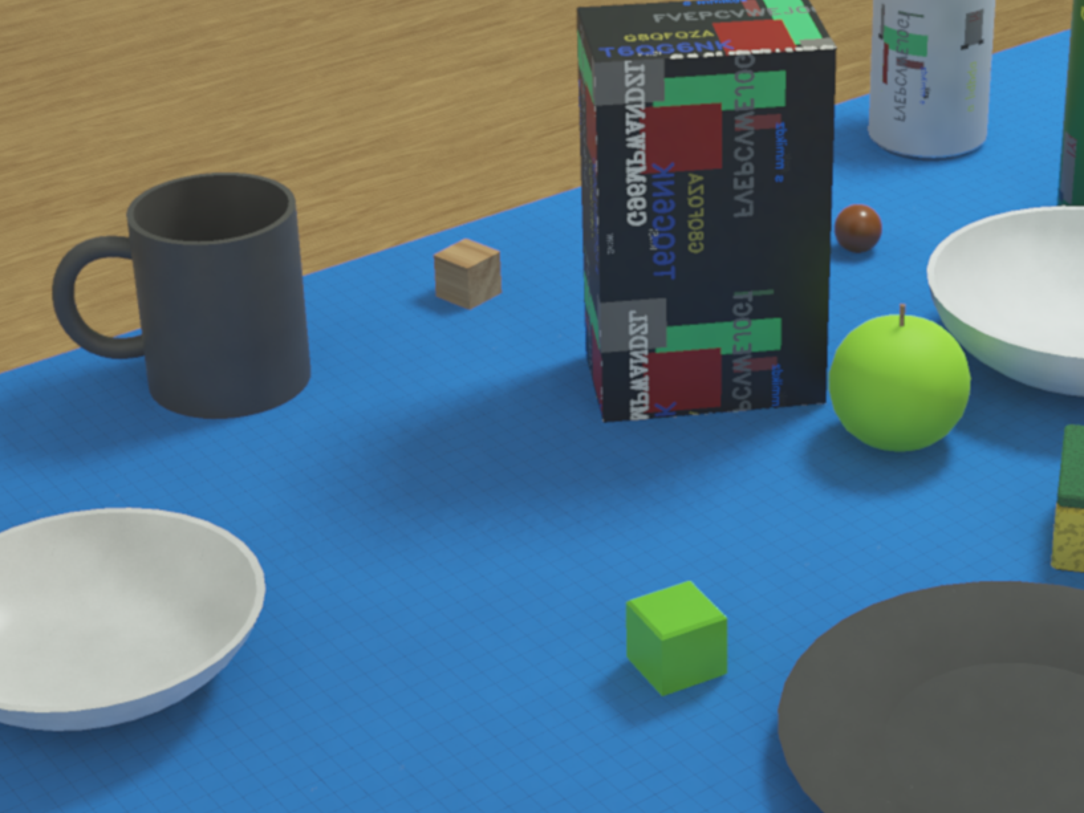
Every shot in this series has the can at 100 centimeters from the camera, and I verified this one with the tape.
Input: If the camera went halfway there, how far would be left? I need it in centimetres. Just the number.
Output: 50
